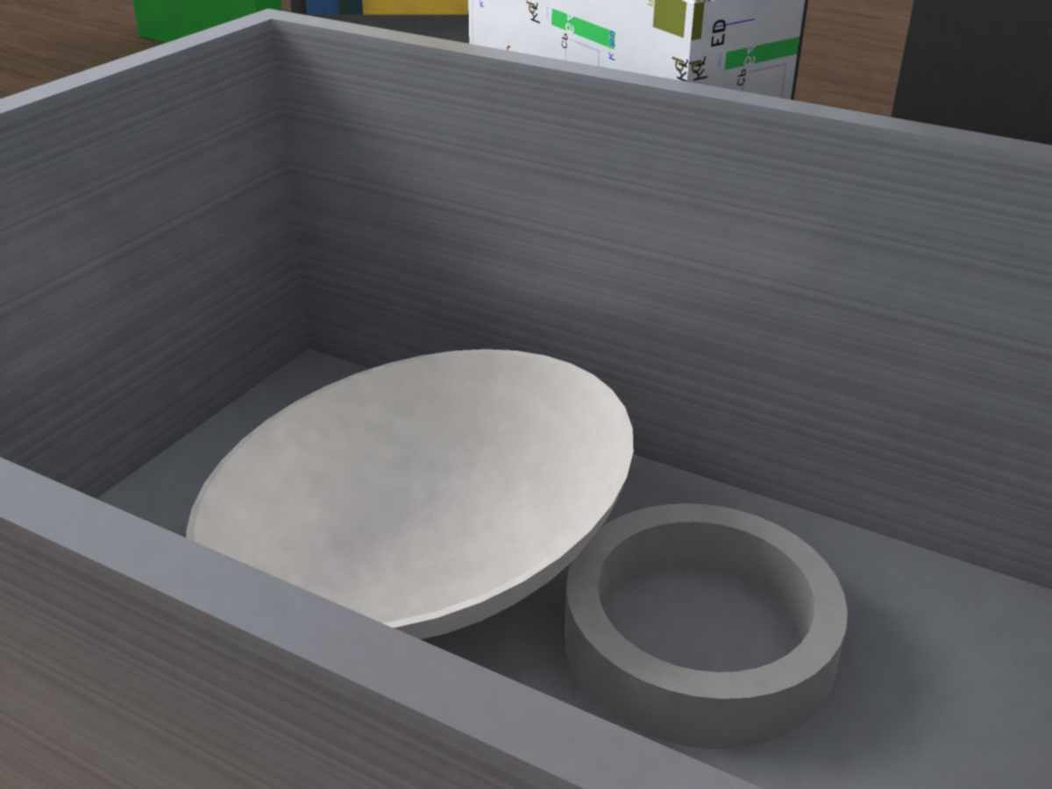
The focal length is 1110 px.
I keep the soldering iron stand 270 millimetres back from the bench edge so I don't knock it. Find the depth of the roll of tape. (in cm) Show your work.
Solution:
Physical size: about 9.4 cm
Edges: (565, 612), (843, 640)
Size in pixels = sqrt((843 - 565)^2 + (640 - 612)^2) = 279 px
Distance = focal length * physical size / size in pixels = 1110 * 9.4 / 279 = 37.4 cm
